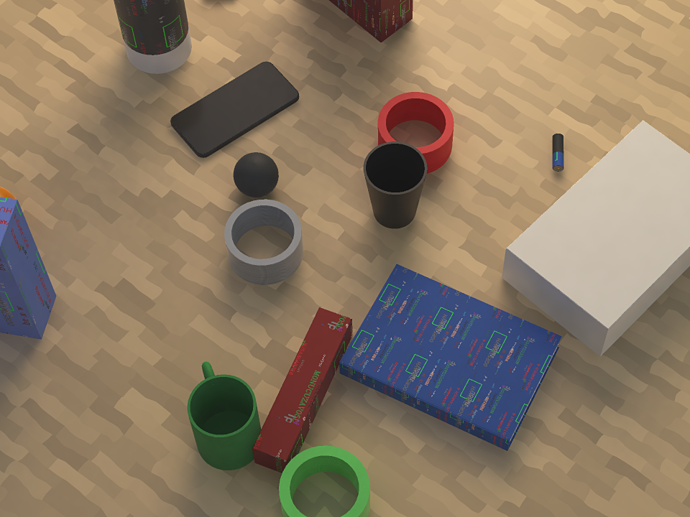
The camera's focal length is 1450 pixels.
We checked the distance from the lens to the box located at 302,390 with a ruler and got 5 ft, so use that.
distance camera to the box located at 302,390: 5 ft
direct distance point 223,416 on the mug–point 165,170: 1 ft
